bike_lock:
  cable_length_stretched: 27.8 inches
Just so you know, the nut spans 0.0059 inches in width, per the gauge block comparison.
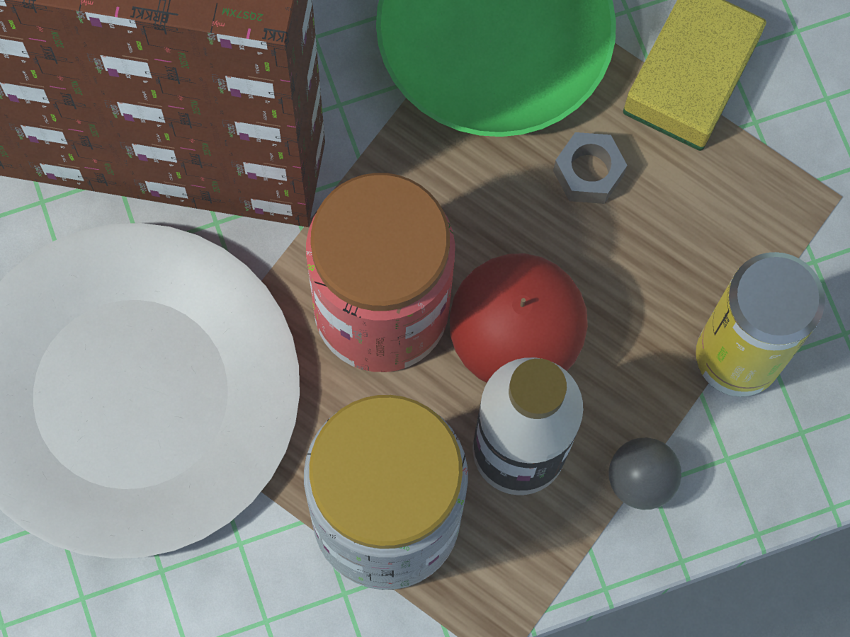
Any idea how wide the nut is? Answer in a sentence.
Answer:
Roughly 1.7 inches. The 0.0059 inches figure must have the wrong number or unit.
